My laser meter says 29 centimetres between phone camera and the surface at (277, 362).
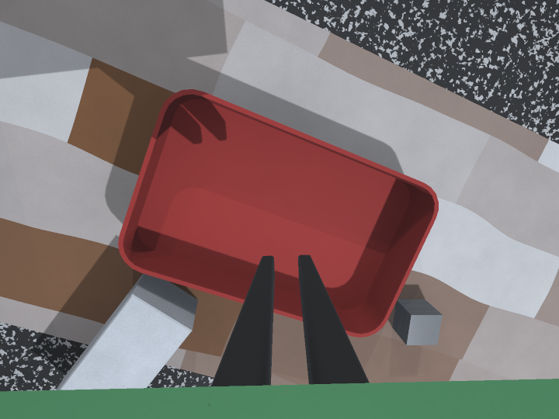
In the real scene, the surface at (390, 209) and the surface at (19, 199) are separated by 25.4 centimetres, point to point.
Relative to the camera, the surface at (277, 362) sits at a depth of 29 centimetres.
